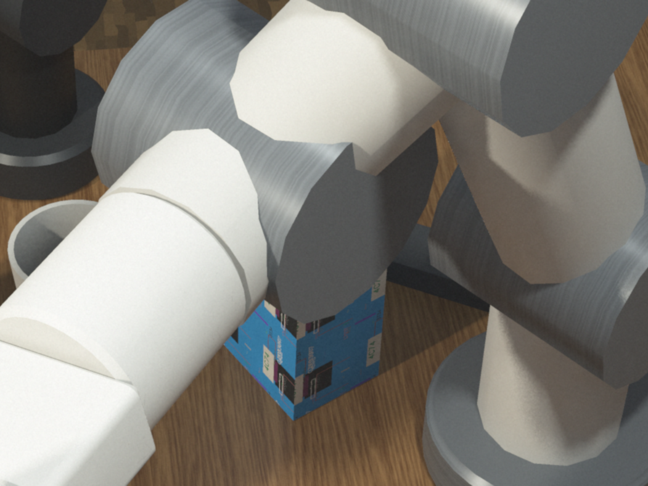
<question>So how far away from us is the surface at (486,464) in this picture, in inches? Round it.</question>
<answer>The camera is 43 inches from the surface at (486,464).</answer>
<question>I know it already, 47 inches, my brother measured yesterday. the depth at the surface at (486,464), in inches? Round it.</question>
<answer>I'll go with the given 47 inches.</answer>
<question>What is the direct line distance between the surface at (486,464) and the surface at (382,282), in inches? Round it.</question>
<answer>5 inches</answer>
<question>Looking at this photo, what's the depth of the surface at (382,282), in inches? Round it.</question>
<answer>48 inches.</answer>
